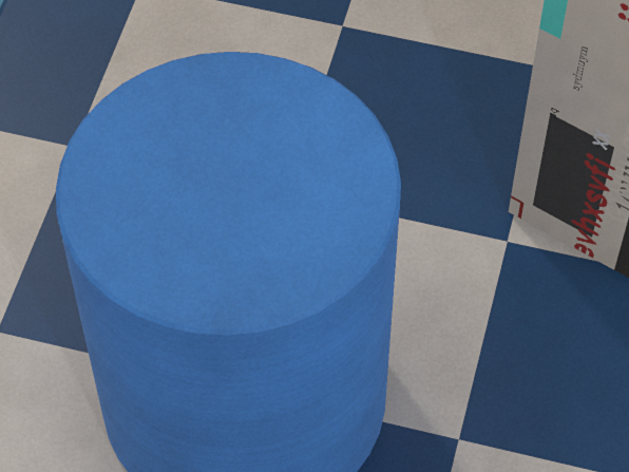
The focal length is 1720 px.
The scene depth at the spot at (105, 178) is 31 cm.
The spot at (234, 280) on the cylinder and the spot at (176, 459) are 5.6 cm apart.
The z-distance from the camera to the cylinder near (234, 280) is 29.8 cm.
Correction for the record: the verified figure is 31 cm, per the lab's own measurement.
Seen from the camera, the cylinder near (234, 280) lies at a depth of 31 cm.
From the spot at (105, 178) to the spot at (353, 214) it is 4.7 cm.
